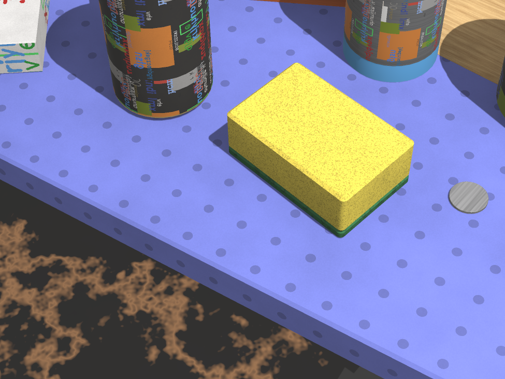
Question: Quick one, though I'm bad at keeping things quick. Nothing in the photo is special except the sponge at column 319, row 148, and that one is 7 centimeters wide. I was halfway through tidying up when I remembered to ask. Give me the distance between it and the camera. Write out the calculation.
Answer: Physical span = 7.0 cm, as given
Edge pixels: (281, 193), (353, 100)
Span in pixels = sqrt((353 - 281)^2 + (193 - 100)^2) = 118 px
Focal length: about 1050 px
Depth = focal length * physical span / span in pixels = 1050 * 7.0 / 118 = 62.3 cm
